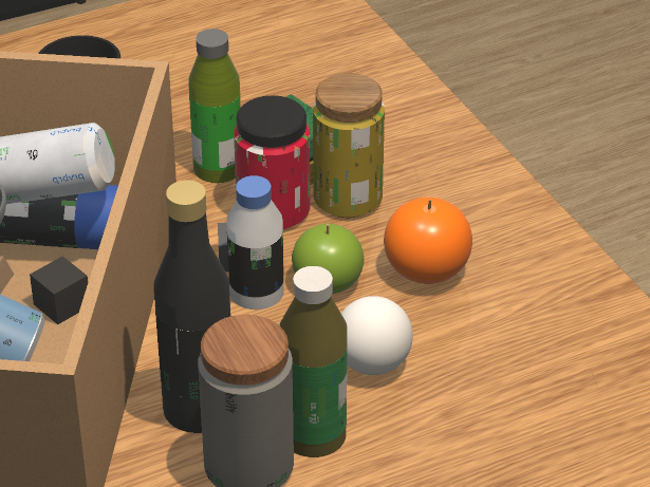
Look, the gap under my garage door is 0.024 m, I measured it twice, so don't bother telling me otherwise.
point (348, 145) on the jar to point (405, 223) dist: 0.1 m
